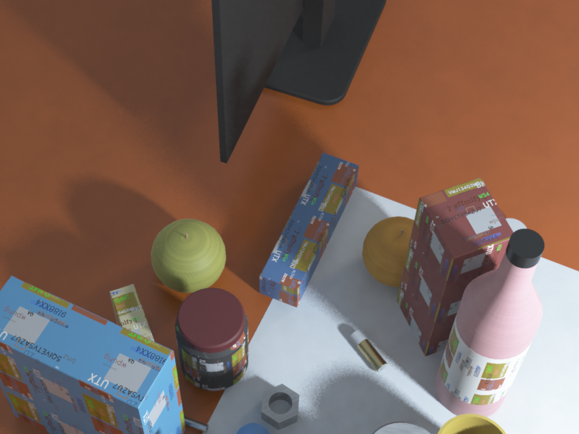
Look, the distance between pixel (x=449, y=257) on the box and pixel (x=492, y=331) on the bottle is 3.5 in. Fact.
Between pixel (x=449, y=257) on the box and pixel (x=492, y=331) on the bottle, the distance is 3.5 in.
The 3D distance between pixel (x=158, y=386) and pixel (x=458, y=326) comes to 12.6 in.
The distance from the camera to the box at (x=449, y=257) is 45.1 in.
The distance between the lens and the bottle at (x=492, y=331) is 43.8 in.
